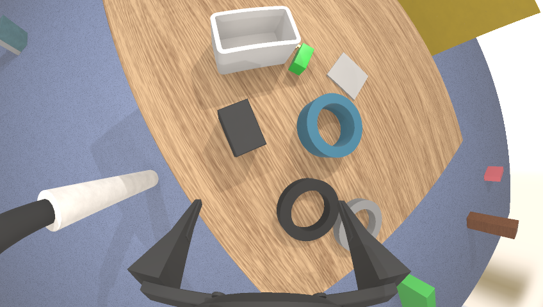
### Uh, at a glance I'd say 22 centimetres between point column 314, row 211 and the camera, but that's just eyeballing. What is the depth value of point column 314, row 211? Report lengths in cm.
around 37.8 centimetres

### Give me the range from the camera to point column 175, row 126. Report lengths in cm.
around 32.3 centimetres

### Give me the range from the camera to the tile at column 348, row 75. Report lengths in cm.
around 39.5 centimetres

